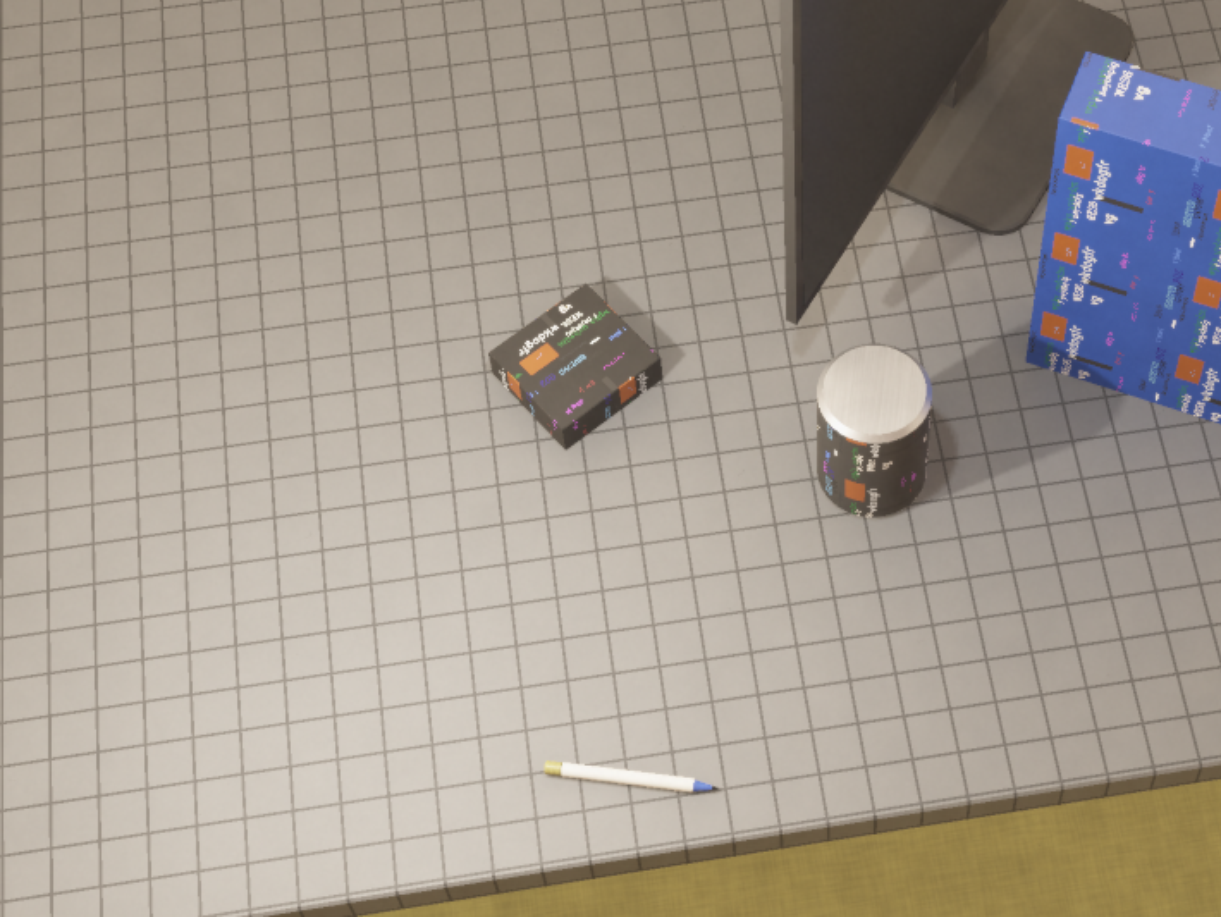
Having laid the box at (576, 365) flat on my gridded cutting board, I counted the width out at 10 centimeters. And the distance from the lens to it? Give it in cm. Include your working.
Physical size = 10.0 cm (given)
Opposite edges: (522, 404), (628, 327)
Size in the image = sqrt((628 - 522)^2 + (404 - 327)^2) = 131 px
Focal length ≈ 2540 px
Distance from the camera = focal length * physical size / size in the image = 2540 * 10.0 / 131 = 193.9 cm
